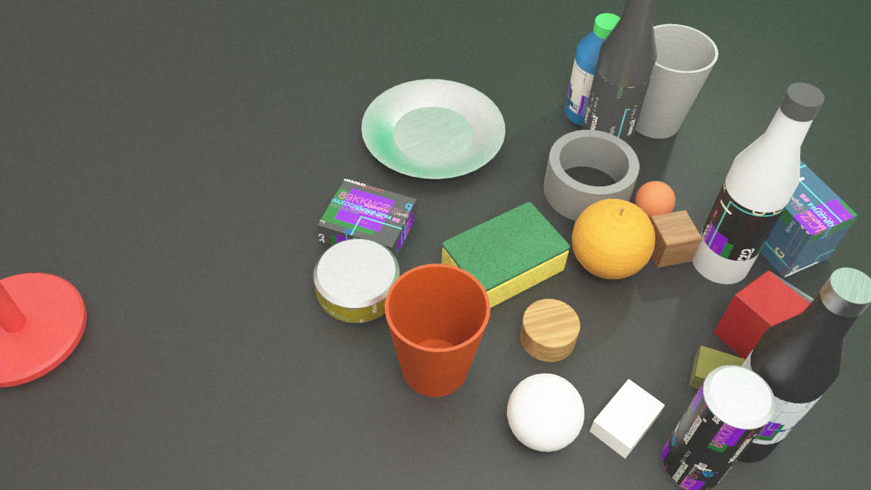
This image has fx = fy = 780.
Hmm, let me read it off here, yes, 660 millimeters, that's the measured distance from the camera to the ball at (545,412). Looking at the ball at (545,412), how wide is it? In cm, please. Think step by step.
Distance: about 66.0 cm (from the question)
Edges: (507, 412), (583, 412)
Span in the image = 583 - 507 = 76 px
Real span = distance * span in the image / focal length = 66.0 * 76 / 780 = 6.4 cm
